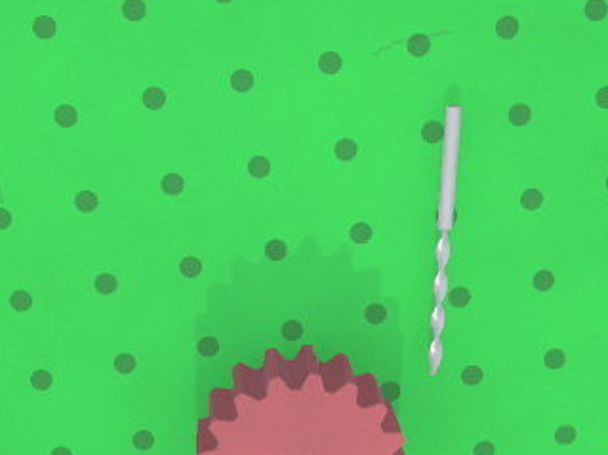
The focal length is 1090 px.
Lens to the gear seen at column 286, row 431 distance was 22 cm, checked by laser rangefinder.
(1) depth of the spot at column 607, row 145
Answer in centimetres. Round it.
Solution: 23 cm
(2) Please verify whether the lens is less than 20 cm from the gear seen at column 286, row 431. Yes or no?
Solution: No
